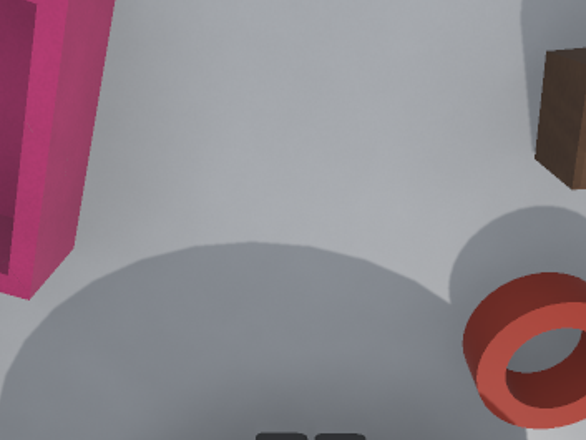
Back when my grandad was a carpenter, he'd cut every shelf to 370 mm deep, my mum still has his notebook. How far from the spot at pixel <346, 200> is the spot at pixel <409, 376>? 72 mm
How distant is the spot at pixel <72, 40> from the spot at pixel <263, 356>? 114 mm
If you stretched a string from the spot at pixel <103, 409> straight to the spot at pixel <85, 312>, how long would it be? 42 mm
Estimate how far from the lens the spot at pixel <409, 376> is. 196 mm
